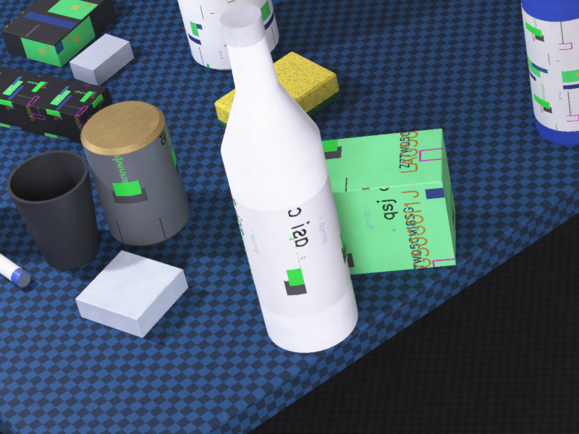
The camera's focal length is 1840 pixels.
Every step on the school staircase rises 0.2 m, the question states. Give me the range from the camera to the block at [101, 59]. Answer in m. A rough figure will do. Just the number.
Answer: 1.8
